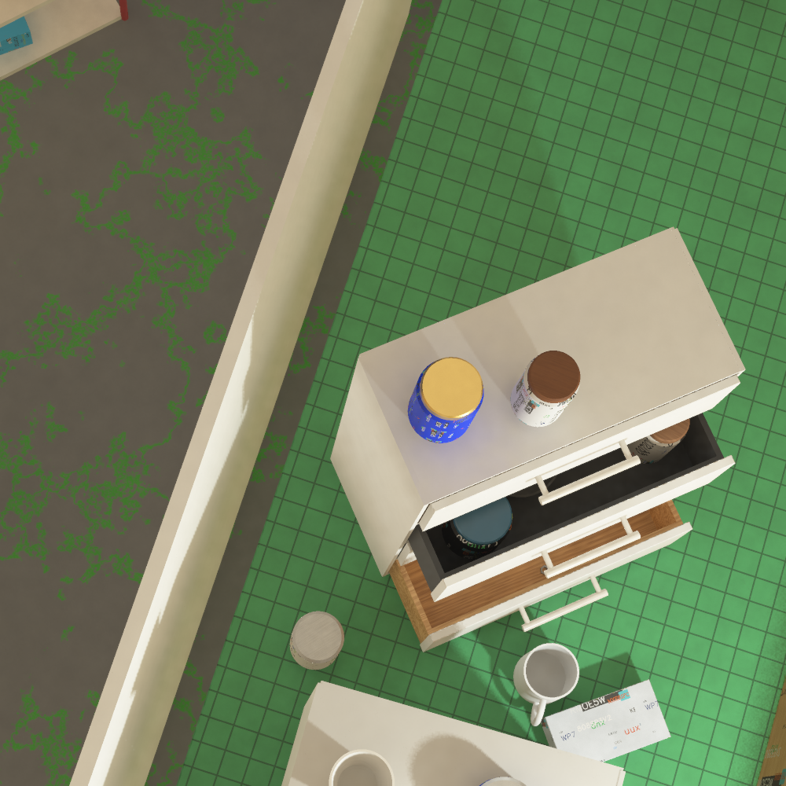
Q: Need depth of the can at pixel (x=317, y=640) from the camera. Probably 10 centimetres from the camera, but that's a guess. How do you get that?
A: True size: about 7.2 cm
Endpoints: (293, 631), (341, 650)
Size in pixels = sqrt((341 - 293)^2 + (650 - 631)^2) = 52 px
Focal length: about 1950 px
Depth = focal length * true size / size in pixels = 1950 * 7.2 / 52 = 270.0 cm
